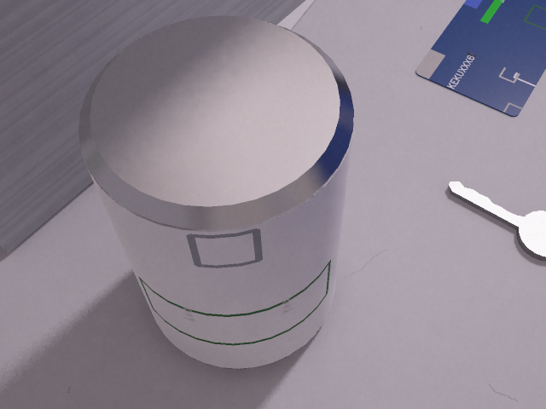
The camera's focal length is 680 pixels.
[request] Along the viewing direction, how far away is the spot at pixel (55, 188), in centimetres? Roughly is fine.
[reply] 28 cm.
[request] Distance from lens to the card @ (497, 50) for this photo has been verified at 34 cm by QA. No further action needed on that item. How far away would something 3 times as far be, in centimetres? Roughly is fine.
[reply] 102 cm.
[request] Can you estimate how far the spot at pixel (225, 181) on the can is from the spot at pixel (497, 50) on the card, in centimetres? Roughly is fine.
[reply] 23 cm.
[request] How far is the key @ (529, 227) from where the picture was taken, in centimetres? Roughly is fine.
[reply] 28 cm.
